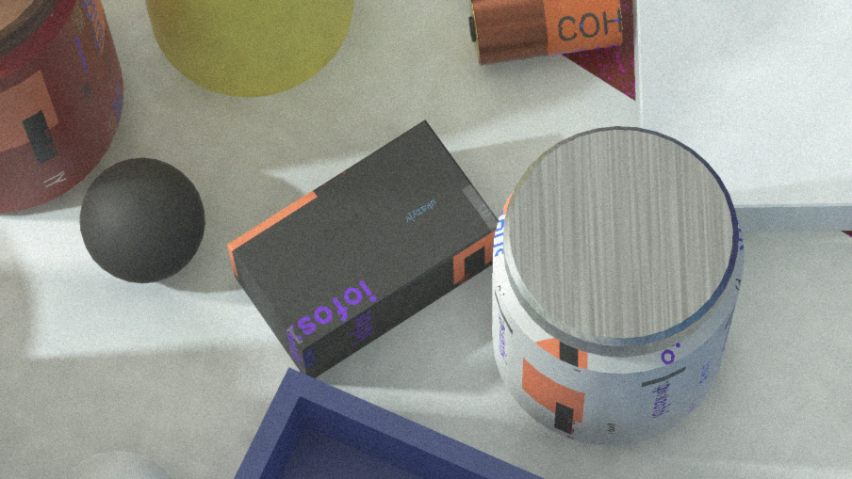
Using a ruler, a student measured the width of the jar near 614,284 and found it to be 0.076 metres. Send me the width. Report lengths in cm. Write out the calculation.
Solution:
Real size: about 7.6 cm, as given
Answer: 7.6 cm
